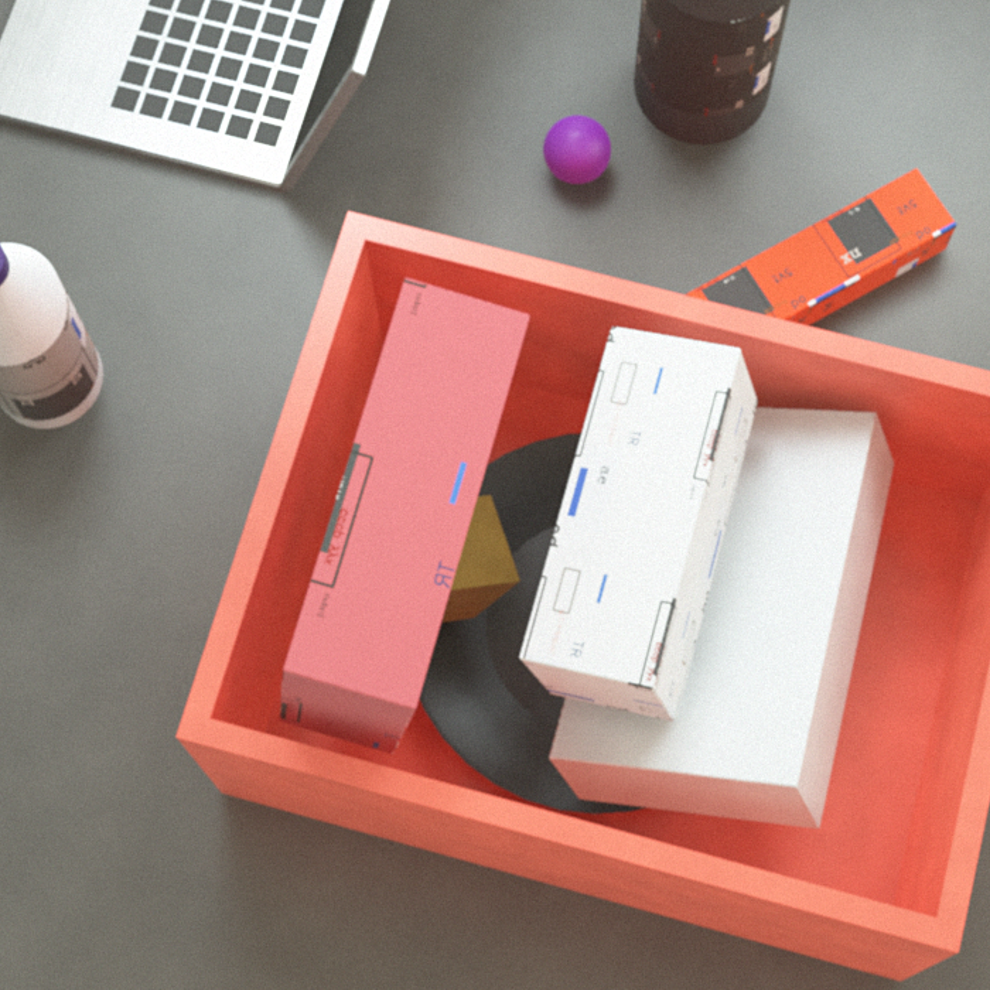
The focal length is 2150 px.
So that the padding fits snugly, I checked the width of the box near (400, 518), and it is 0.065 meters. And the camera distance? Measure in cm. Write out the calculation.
Physical size = 6.5 cm (from the question)
Edges: (336, 497), (463, 535)
Apparent size = sqrt((463 - 336)^2 + (535 - 497)^2) = 133 px
Depth = focal length * physical size / apparent size = 2150 * 6.5 / 133 = 105.1 cm
